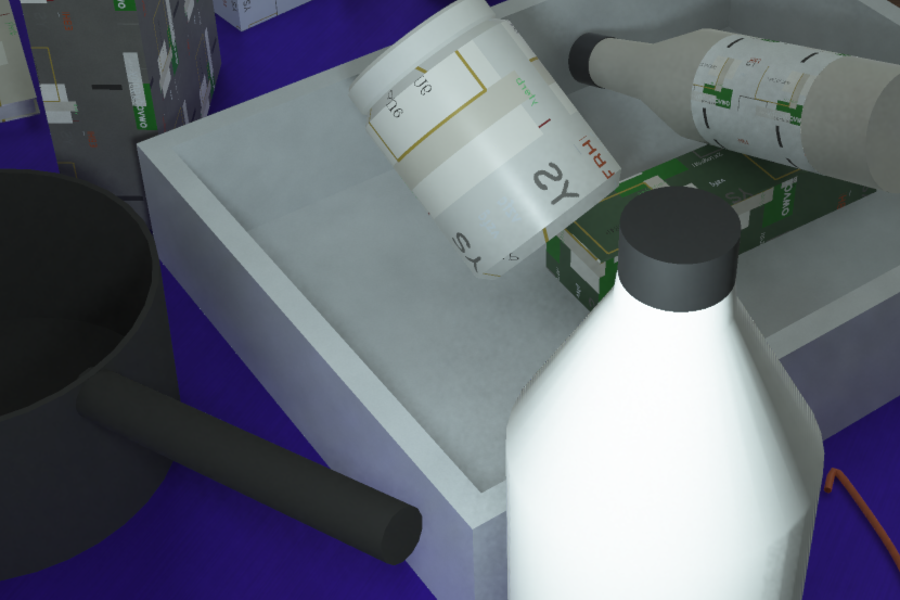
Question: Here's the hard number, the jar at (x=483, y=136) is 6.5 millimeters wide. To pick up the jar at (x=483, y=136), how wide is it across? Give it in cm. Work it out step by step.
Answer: 6.5 millimeters can't be right, so I'll go by the picture.
Distance from the camera ≈ 74.6 cm
Opposite edges: (406, 35), (556, 233)
Size in pixels = √((556 - 406)² + (233 - 35)²) = 248 px
Focal length ≈ 1640 px
Real size = distance from the camera × size in pixels / focal length = 74.6 × 248 / 1640 = 11.3 cm
